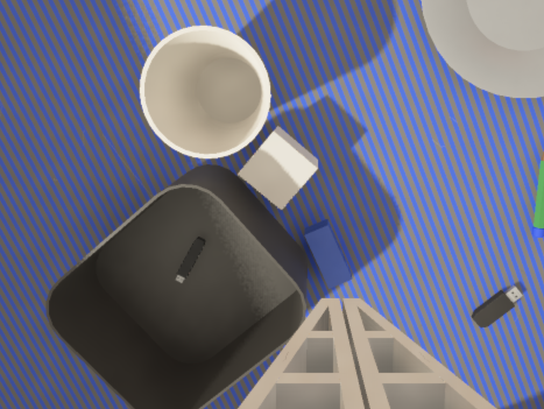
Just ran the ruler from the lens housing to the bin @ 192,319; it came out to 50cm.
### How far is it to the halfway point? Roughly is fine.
It works out to 25cm.

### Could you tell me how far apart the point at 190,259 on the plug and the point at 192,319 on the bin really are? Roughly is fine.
The 3D distance between the point at 190,259 on the plug and the point at 192,319 on the bin comes to 7cm.

